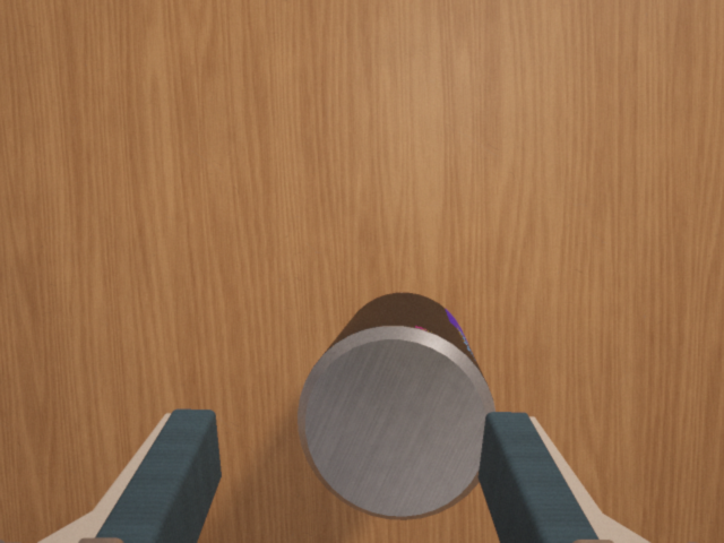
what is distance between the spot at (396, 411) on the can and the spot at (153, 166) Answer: ~218 mm
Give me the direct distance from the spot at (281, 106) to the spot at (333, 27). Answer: ~54 mm
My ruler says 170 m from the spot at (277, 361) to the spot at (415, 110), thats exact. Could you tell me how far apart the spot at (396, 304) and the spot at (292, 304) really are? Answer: ~86 mm
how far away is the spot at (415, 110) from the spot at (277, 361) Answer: It looks closer to 171 mm, so I'd double-check that 170 m.
